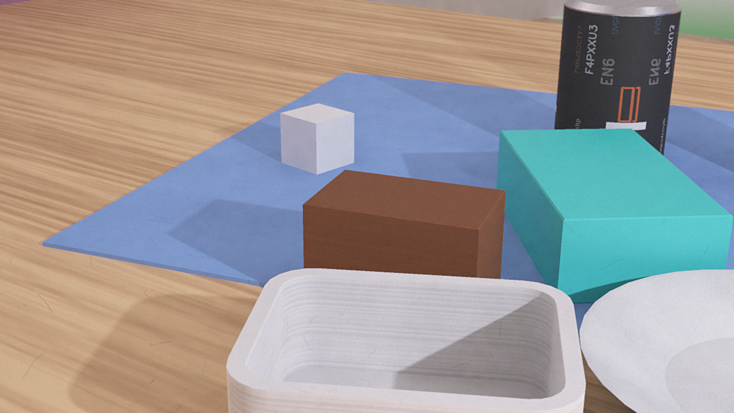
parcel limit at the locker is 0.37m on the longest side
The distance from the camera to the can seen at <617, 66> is 0.614m.
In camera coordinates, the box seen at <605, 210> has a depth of 0.465m.
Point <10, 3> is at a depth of 1.253m.
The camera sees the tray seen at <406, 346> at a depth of 0.404m.
